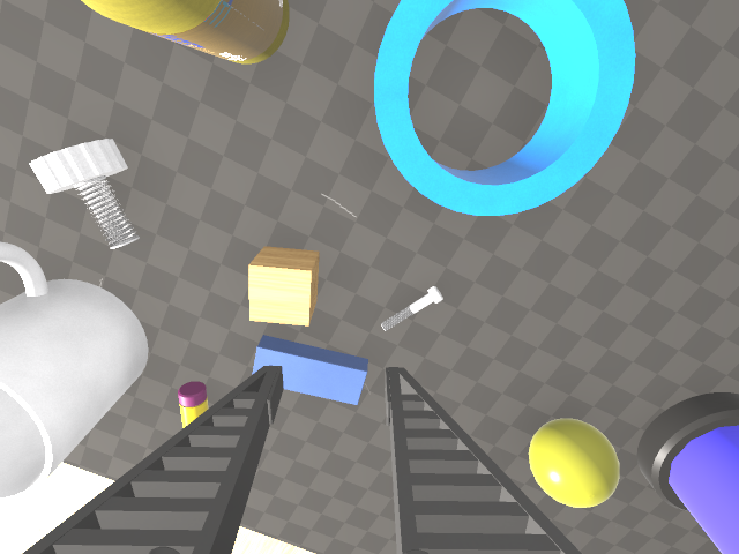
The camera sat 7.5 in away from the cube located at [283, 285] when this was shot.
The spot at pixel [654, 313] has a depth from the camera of 8.8 in.
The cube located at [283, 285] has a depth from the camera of 7.5 in.
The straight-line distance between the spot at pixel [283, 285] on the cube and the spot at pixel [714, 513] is 9.5 in.
